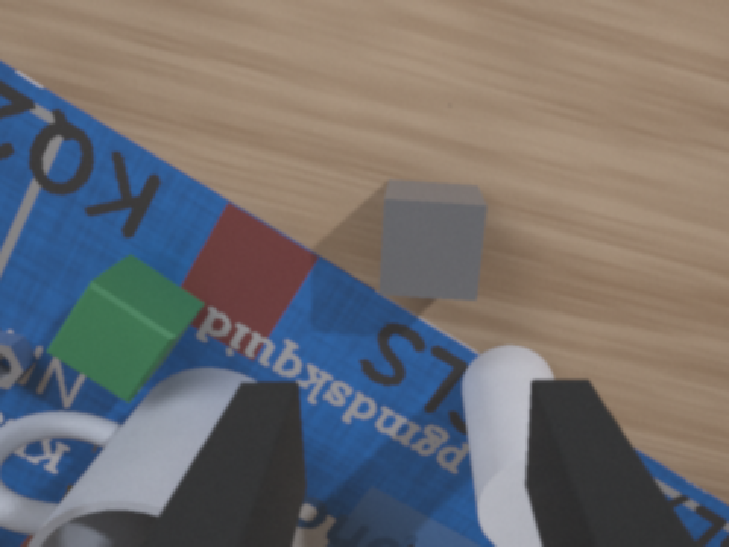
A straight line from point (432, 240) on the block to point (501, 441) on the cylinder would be 6.7 cm long.
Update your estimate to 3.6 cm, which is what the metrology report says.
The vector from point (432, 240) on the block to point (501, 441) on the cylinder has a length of 3.6 cm.
